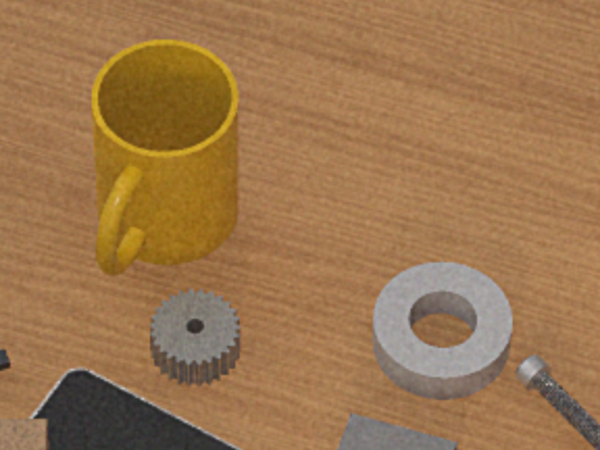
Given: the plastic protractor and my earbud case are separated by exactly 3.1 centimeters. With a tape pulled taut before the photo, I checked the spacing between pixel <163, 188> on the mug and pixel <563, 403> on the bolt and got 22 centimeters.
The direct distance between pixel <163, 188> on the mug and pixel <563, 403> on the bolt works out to 22 centimeters.
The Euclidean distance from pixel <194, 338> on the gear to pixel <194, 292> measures 3 centimeters.
